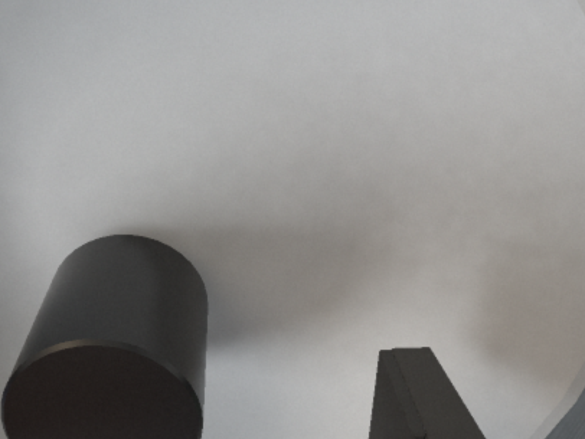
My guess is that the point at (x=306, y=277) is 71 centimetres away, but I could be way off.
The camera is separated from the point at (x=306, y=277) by 16.3 centimetres.
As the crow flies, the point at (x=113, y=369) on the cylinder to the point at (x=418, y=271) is 7.5 centimetres.
